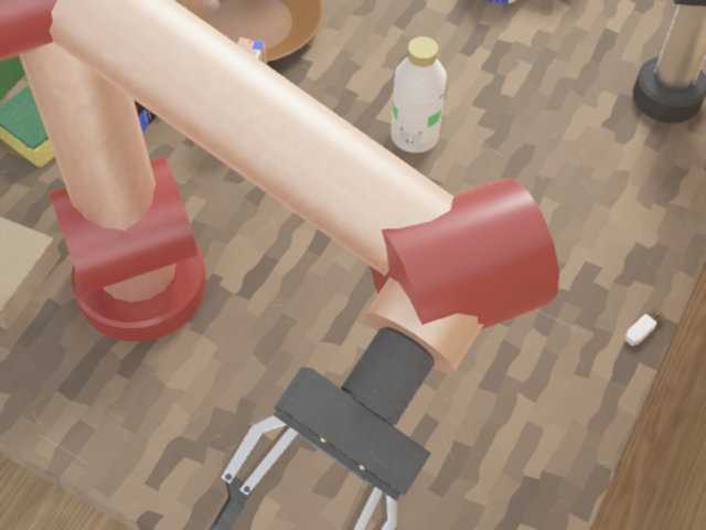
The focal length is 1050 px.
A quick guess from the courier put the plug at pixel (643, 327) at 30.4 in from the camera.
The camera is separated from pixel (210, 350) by 40.5 in.
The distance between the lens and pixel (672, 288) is 42.3 in.
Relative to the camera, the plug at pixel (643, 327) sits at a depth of 40.7 in.
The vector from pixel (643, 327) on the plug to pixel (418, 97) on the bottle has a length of 12.9 in.
